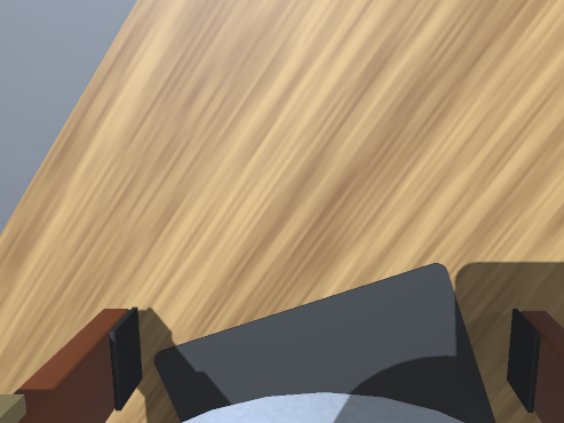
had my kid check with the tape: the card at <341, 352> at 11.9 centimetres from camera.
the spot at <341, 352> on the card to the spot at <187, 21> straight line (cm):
7.3
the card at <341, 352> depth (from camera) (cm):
11.9
